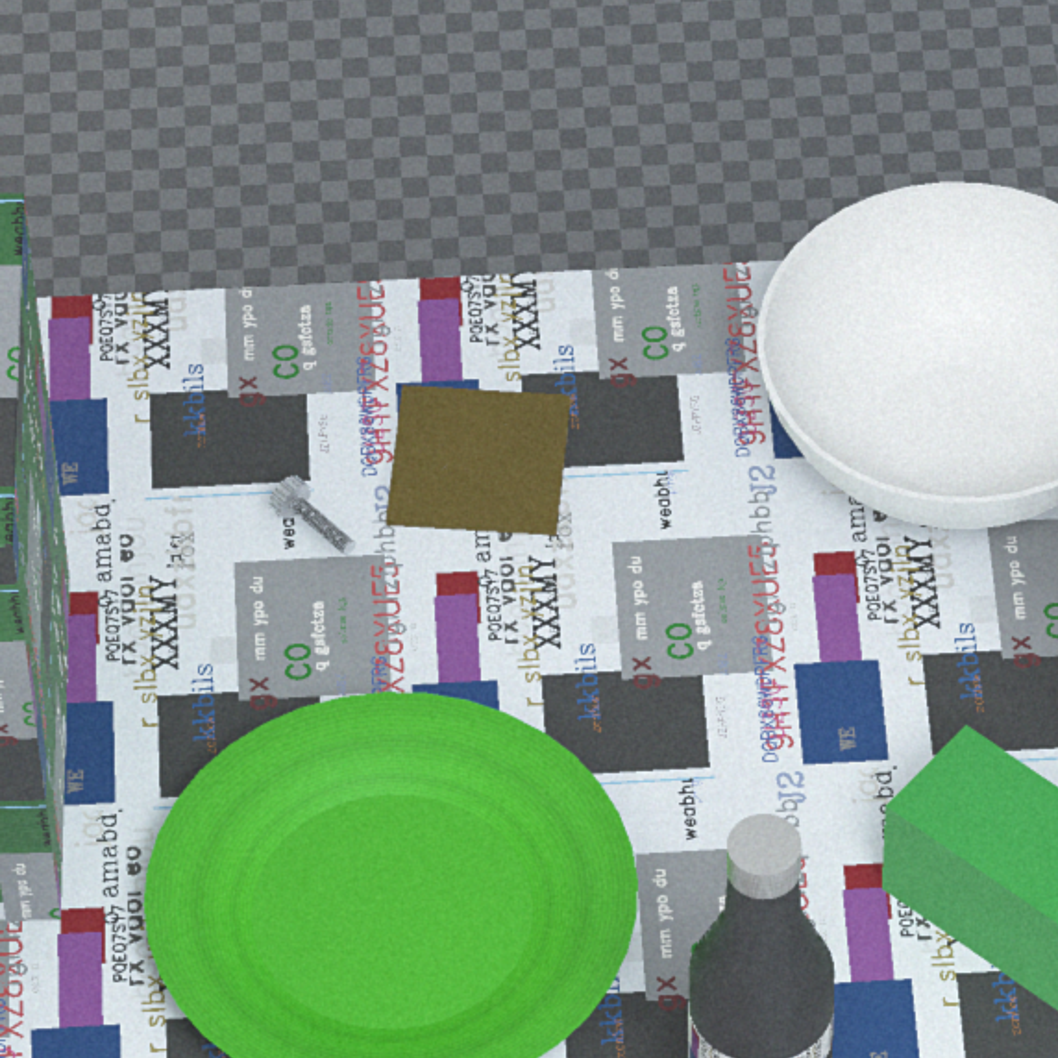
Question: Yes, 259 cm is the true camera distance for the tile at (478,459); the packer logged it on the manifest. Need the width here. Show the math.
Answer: Depth ≈ 259.0 cm (your figure)
Opposite edges: (395, 455), (563, 465)
Apparent span = √((563 − 395)² + (465 − 455)²) = 168 px
Focal length ≈ 6880 px
Physical span = depth × apparent span / focal length = 259.0 × 168 / 6880 = 6.3 cm
